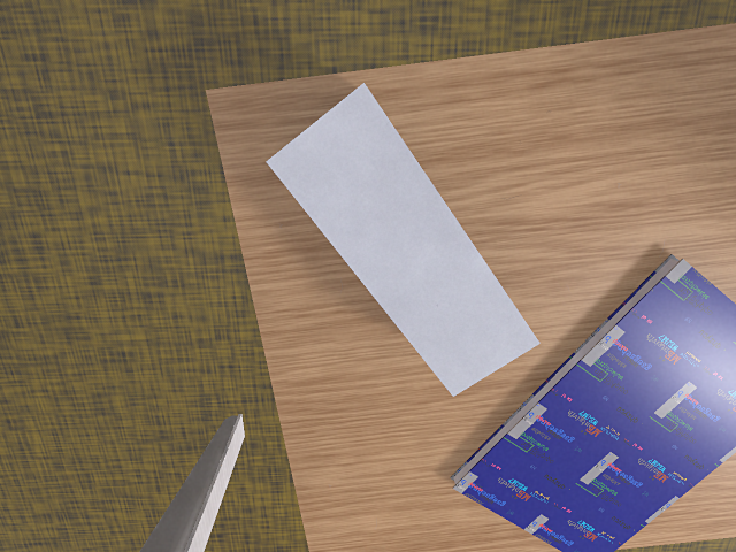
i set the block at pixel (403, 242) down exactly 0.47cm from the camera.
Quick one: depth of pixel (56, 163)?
23cm.

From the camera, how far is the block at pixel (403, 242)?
0.47cm can't be right. It looks like about 19.7cm.

